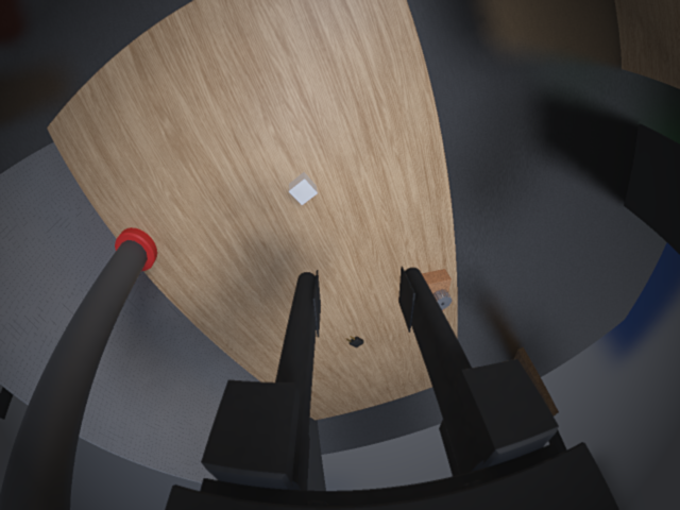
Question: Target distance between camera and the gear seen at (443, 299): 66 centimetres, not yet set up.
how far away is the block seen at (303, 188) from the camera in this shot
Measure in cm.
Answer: around 39.3 centimetres

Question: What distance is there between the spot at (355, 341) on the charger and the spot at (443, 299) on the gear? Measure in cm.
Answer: around 24.8 centimetres

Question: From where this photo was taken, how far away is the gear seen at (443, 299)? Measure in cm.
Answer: around 54.9 centimetres

